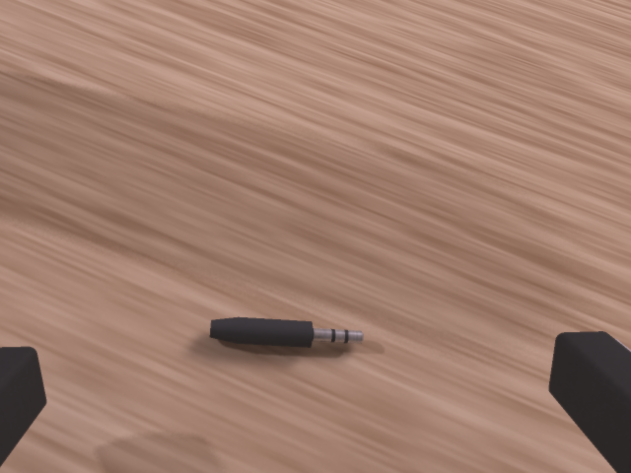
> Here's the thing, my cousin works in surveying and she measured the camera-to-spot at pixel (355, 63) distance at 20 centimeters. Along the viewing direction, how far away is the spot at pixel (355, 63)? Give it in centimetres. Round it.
20 centimeters
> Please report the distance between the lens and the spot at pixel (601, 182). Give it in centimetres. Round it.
approx. 19 centimeters
